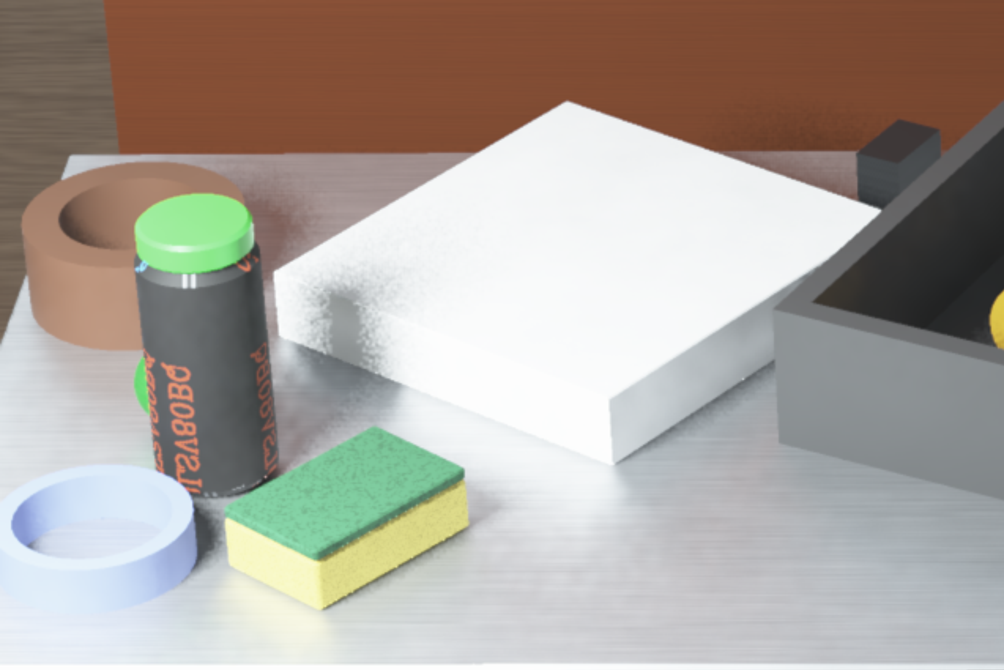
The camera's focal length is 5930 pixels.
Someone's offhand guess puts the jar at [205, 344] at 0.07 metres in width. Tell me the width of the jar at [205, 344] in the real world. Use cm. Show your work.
Distance from the camera ≈ 282.7 cm
Edge pixels: (144, 351), (266, 339)
Span in the image = √((266 - 144)² + (351 - 339)²) = 123 px
Physical span = distance from the camera · span in the image / focal length = 282.7 · 123 / 5930 = 5.9 cm
